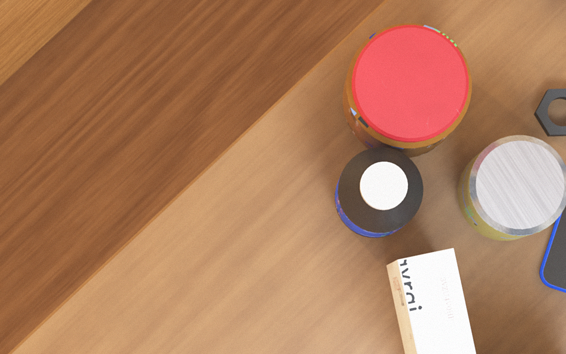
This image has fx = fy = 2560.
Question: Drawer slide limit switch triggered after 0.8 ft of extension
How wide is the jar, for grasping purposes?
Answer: Around 0.3 ft across.

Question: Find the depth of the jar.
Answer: The depth is 5.5 ft.

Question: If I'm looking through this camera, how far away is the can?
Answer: Somewhere near 5.5 ft.

